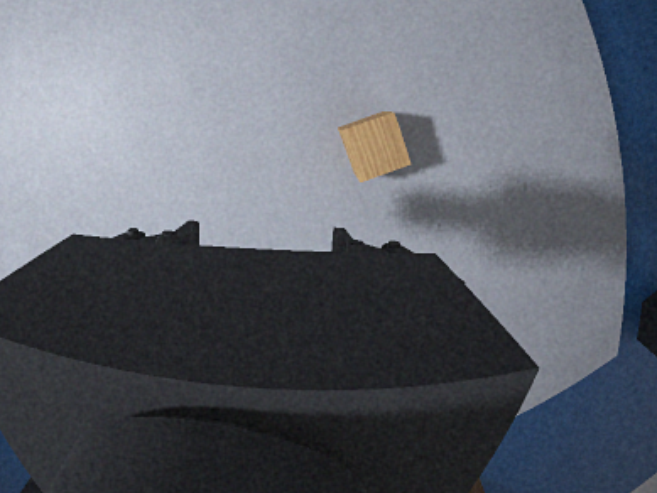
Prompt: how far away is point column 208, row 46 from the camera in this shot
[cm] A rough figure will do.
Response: It's 22 centimetres away.

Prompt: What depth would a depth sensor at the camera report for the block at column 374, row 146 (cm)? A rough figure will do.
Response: Depth: 22 centimetres.

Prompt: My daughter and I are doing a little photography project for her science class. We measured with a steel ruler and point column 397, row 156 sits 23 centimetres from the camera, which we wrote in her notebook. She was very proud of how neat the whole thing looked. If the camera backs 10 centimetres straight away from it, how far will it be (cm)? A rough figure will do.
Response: That would be 33 centimetres.

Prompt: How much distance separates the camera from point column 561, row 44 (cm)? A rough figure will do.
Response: The depth is 23 centimetres.

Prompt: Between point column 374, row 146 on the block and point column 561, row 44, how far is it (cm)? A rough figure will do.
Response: It comes to 21 centimetres.

